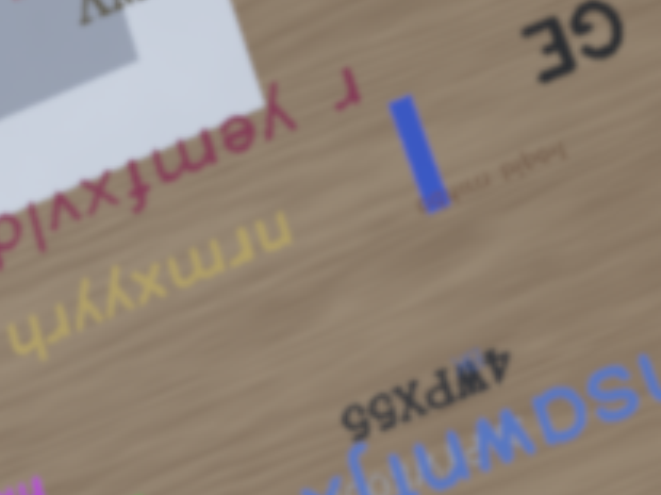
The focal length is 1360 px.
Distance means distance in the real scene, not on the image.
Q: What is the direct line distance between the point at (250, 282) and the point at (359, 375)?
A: about 1.1 inches
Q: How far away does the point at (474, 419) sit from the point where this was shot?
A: about 9.8 inches
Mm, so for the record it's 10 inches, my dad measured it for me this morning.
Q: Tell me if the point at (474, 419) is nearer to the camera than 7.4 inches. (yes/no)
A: no
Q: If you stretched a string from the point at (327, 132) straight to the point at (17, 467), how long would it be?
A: about 3.5 inches
